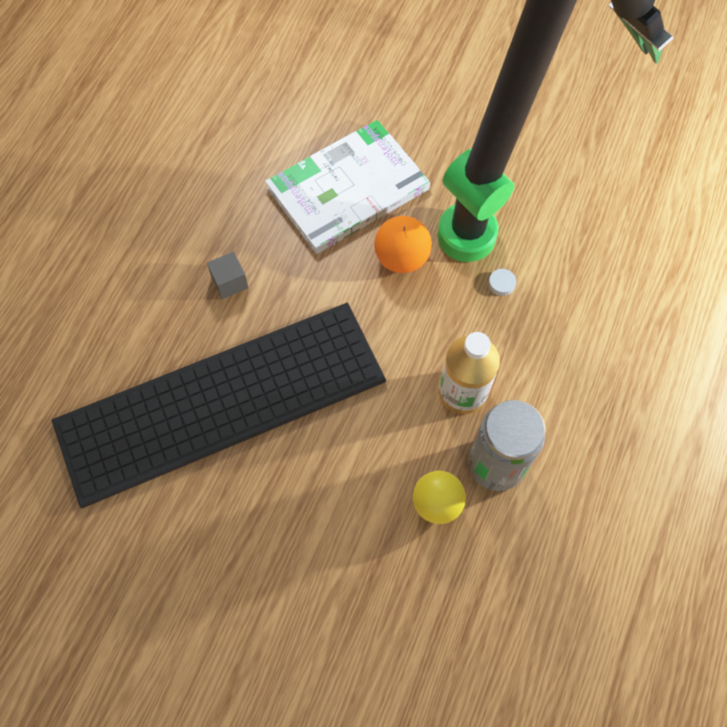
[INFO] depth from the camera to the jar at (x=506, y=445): 100 centimeters
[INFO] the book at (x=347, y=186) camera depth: 129 centimeters
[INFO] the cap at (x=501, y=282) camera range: 124 centimeters
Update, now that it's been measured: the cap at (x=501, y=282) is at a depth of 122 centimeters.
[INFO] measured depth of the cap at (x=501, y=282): 122 centimeters
